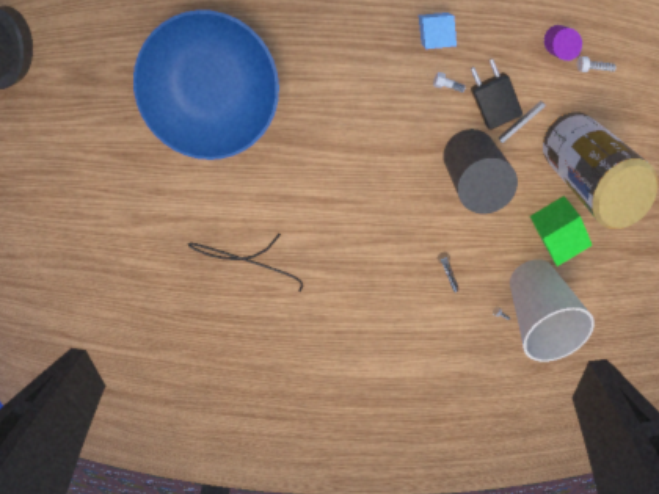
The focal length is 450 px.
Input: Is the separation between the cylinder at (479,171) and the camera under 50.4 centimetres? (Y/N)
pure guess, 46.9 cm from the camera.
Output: Y
